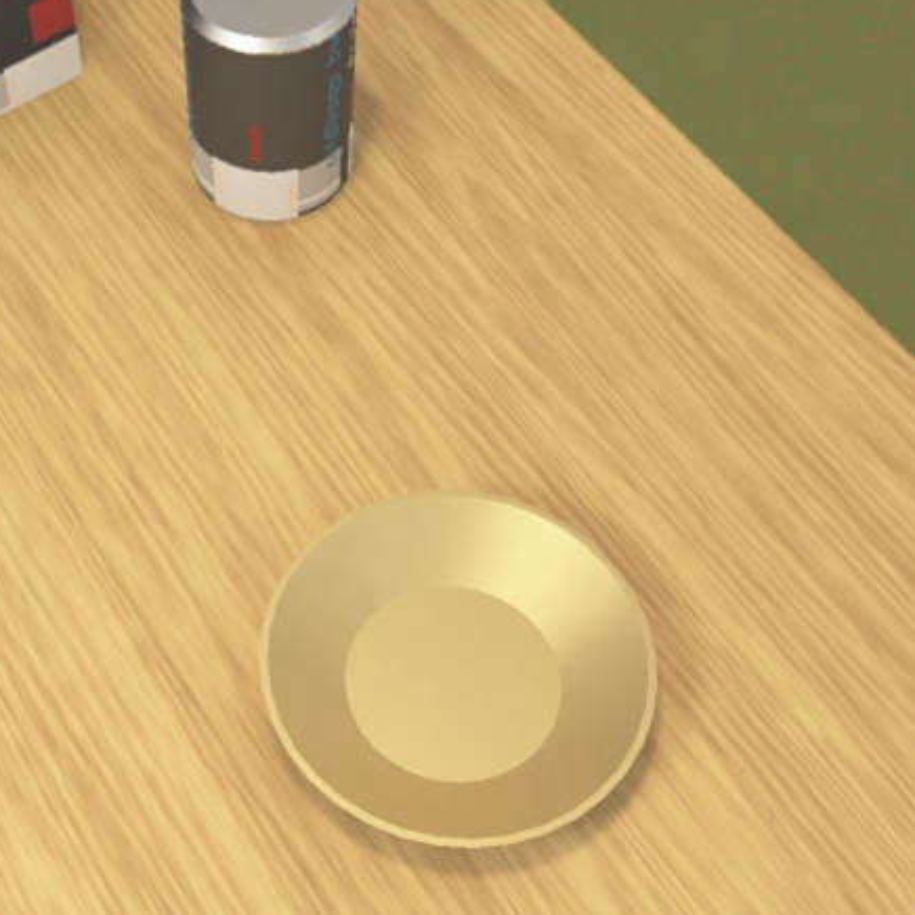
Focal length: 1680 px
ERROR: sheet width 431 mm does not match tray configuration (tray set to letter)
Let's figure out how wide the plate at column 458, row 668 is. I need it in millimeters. 144
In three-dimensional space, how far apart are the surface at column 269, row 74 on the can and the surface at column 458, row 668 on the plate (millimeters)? 252
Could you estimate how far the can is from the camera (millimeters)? 687
